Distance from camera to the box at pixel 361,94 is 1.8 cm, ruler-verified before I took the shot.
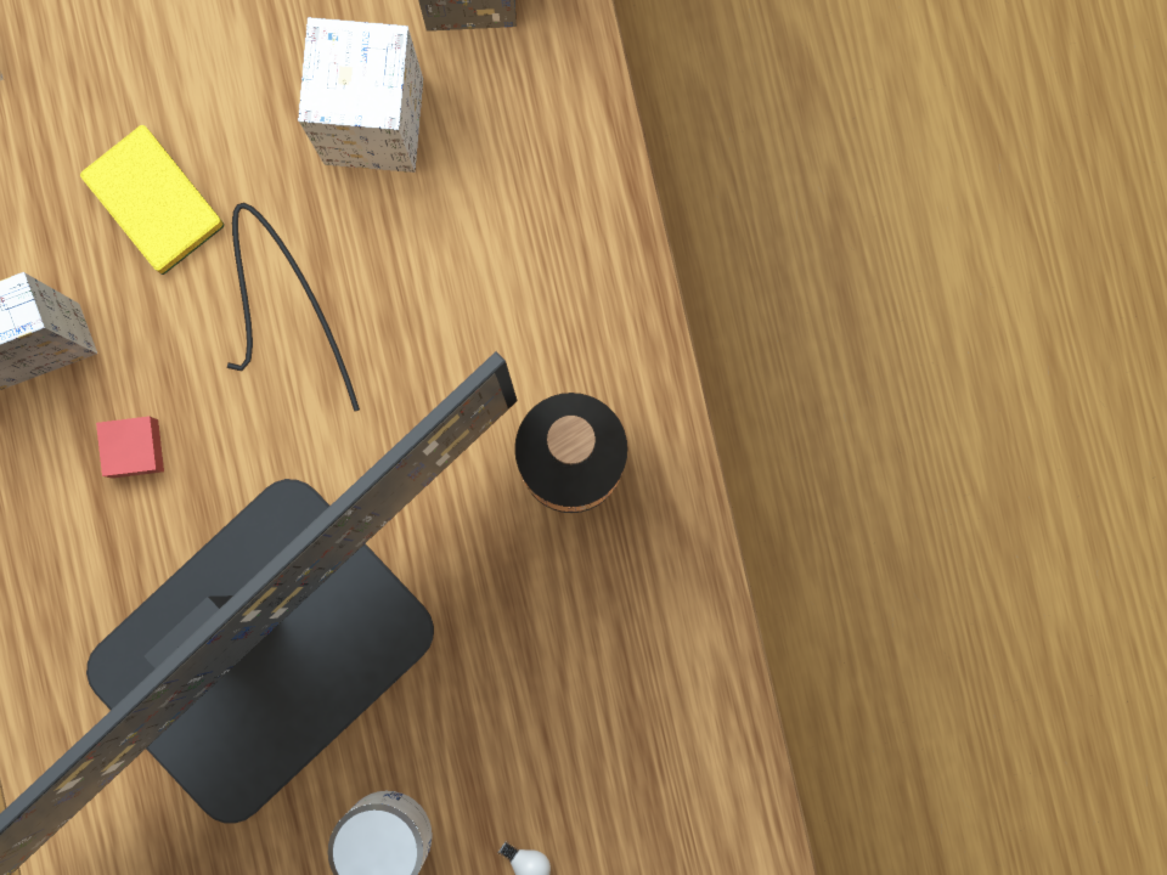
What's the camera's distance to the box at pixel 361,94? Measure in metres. I think there's been a mix-up: it looks like 1.75 meters, not 1.8 cm.
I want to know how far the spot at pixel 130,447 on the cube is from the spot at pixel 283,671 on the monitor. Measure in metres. 0.2 meters
